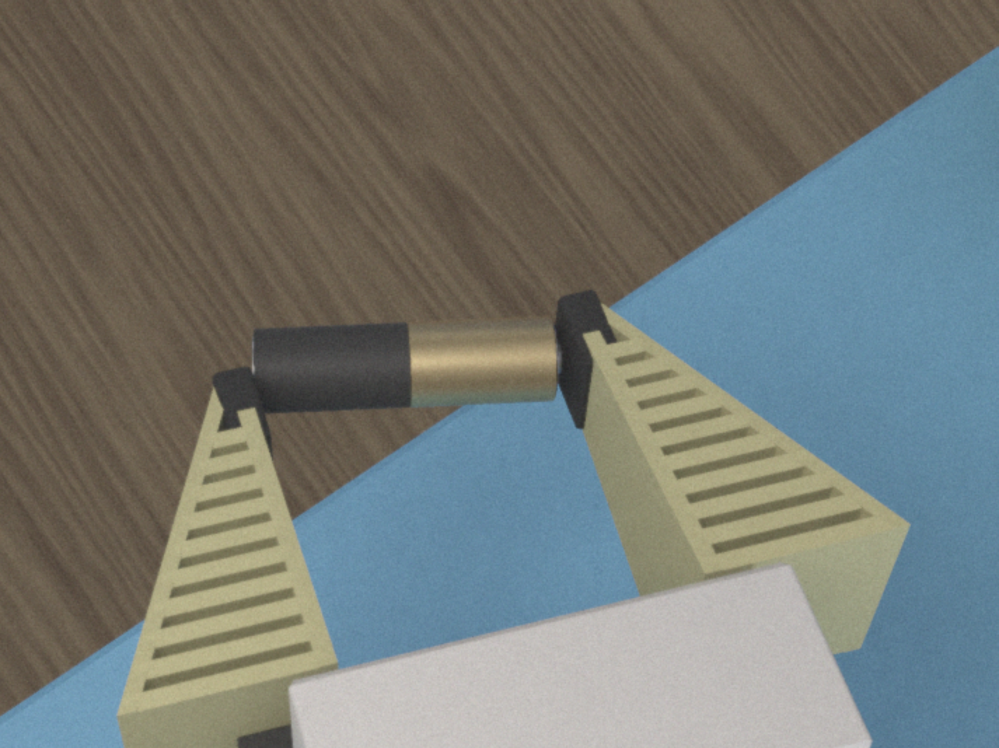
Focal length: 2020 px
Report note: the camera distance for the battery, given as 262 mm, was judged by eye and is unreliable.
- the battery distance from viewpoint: 330 mm.
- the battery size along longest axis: 50 mm.
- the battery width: 14 mm.
